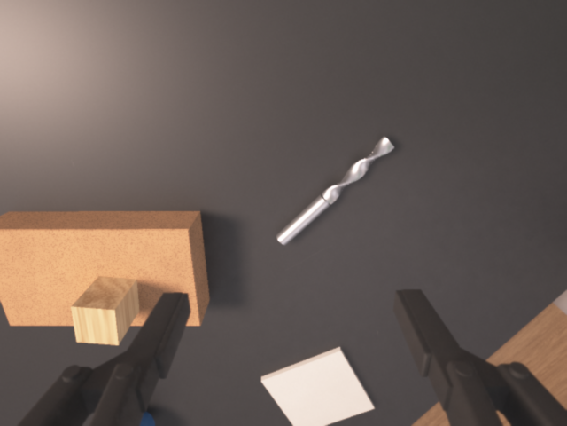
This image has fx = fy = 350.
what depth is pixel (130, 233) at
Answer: 264 millimeters
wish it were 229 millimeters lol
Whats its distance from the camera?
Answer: 264 millimeters
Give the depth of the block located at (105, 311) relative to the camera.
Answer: 243 millimeters
